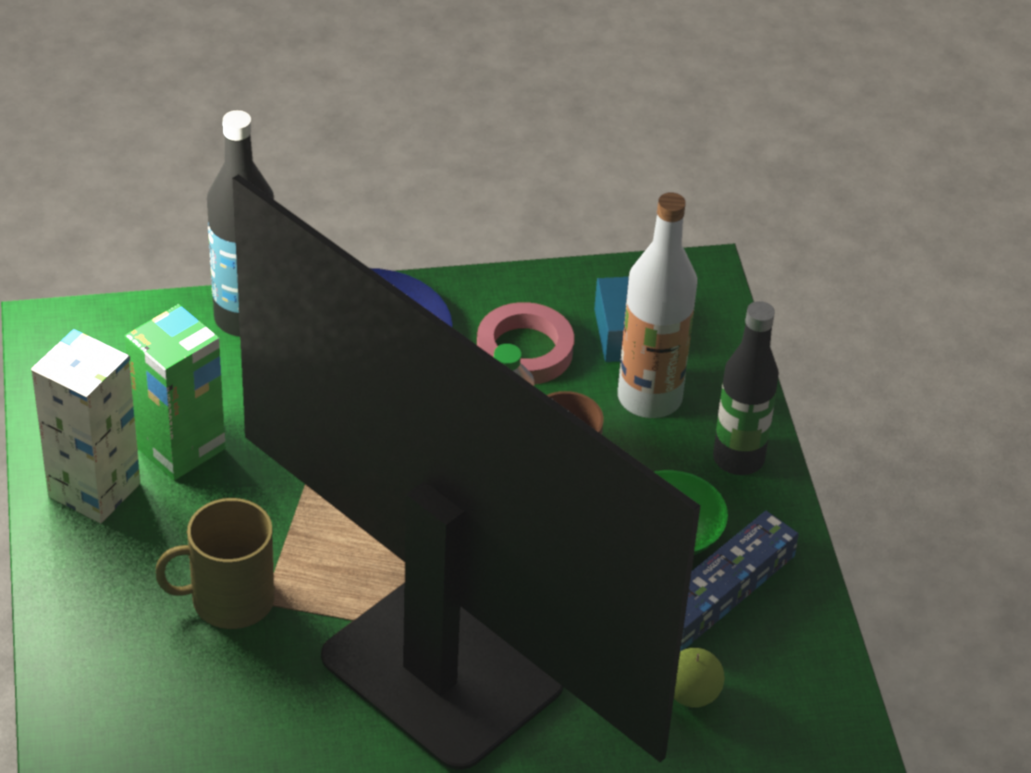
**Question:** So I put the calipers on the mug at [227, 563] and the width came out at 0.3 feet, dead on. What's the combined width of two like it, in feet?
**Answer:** 0.6 feet

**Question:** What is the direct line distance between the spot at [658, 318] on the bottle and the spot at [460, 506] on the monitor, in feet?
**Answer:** 1.2 feet

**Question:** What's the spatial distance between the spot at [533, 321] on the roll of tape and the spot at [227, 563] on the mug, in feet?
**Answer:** 1.5 feet

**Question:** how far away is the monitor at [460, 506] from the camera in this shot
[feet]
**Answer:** 6.6 feet

